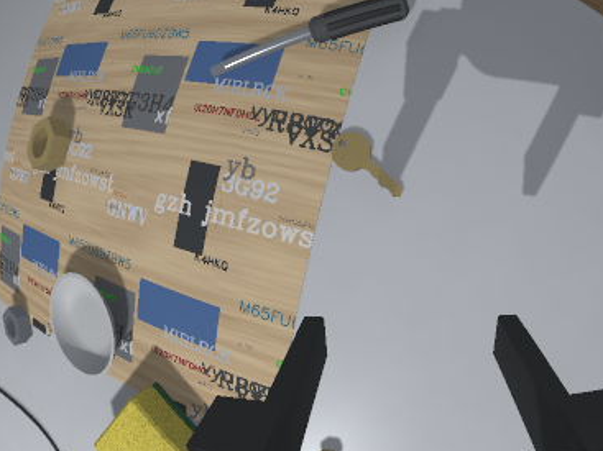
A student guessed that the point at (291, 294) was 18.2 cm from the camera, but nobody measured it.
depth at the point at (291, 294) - 21.4 cm
